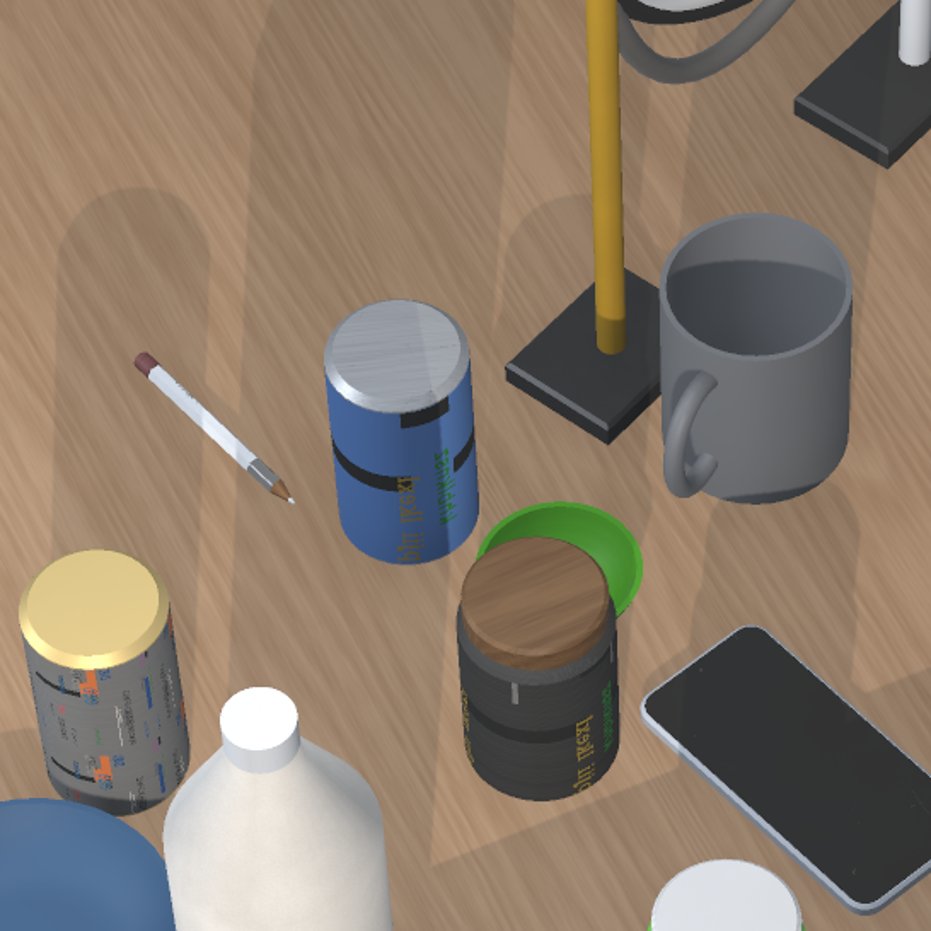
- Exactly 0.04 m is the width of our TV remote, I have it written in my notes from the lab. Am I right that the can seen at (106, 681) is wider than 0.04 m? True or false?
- True
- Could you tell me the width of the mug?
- 0.09 m
